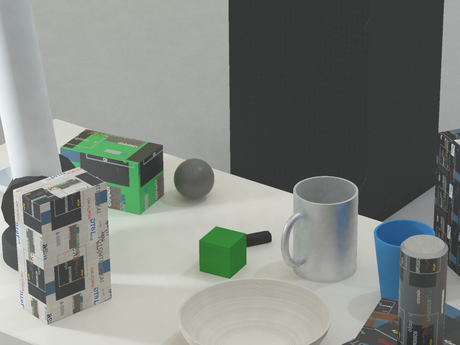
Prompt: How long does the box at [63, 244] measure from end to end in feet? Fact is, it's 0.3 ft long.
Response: 0.3 ft.

